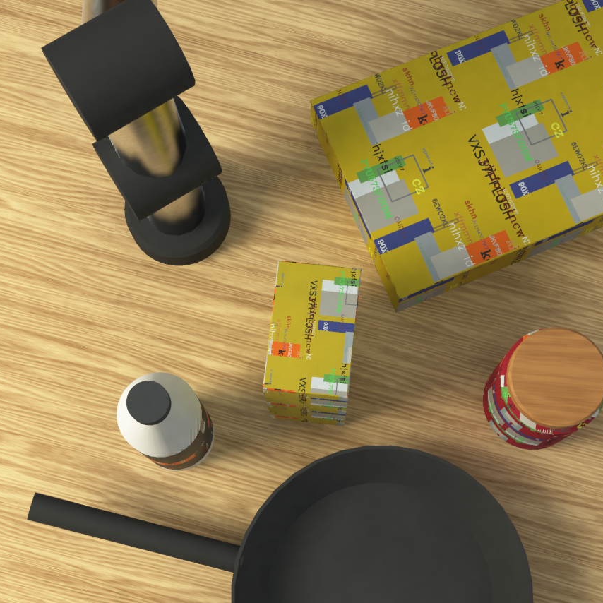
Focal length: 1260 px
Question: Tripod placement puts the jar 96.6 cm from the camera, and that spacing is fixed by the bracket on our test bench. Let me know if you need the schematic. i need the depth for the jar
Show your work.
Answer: Depth: about 96.6 cm (given)
Answer: 96.6 cm
